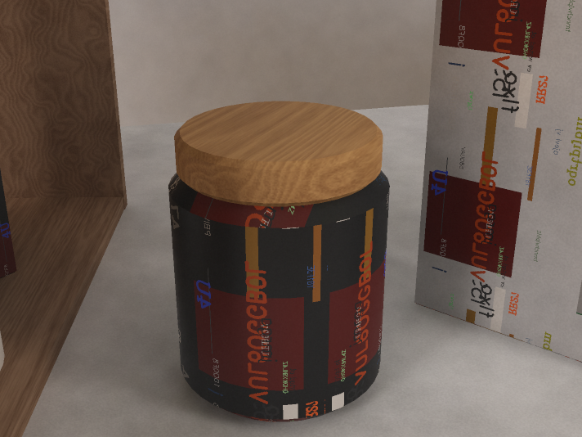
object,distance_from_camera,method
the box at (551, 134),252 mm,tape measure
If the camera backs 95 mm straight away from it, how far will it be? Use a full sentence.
It works out to 347 mm.
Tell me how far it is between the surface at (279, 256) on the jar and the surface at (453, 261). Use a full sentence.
As the crow flies, the surface at (279, 256) on the jar to the surface at (453, 261) is 101 mm.
